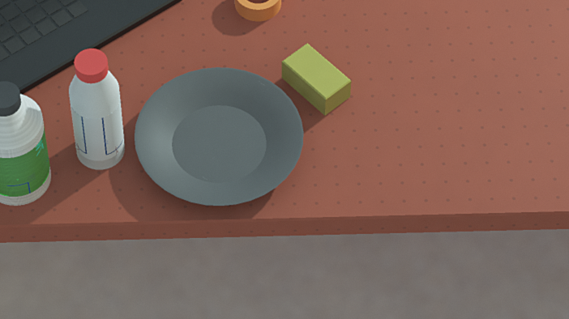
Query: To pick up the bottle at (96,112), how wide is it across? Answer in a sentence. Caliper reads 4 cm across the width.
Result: The span of the bottle at (96,112) from edge to edge is 4 cm.
